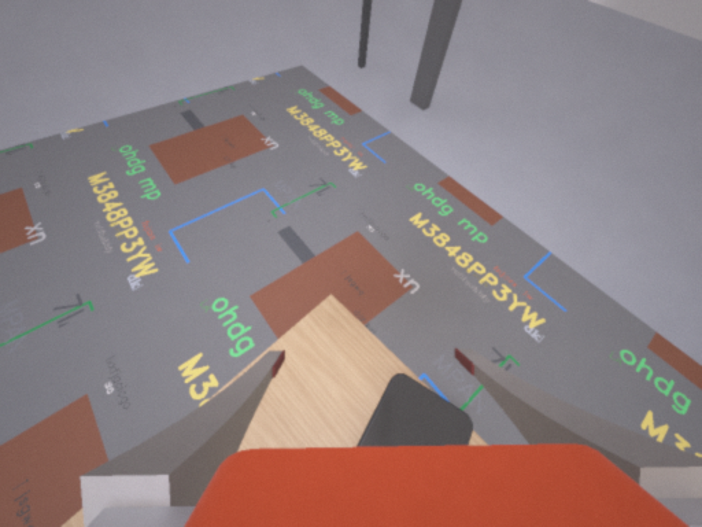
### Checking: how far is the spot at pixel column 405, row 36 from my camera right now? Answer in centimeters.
209.1 centimeters

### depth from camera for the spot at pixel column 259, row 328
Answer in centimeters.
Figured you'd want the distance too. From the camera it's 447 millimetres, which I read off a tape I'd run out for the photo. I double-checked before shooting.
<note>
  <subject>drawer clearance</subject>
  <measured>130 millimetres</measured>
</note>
44.7 centimeters

